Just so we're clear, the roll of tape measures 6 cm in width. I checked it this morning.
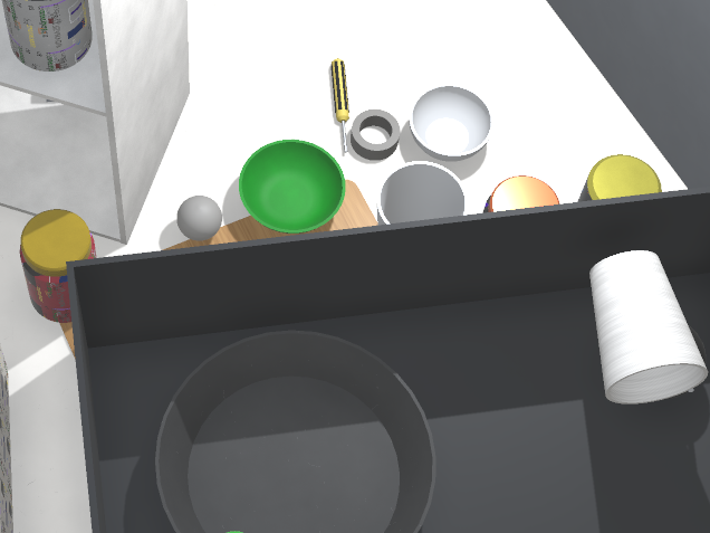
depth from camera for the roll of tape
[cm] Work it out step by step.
Physical span = 6.0 cm (given)
Edge pixels: (351, 135), (399, 135)
Apparent span = 399 - 351 = 48 px
Focal length ≈ 1610 px
Depth = focal length · physical span / apparent span = 1610 · 6.0 / 48 = 201.2 cm
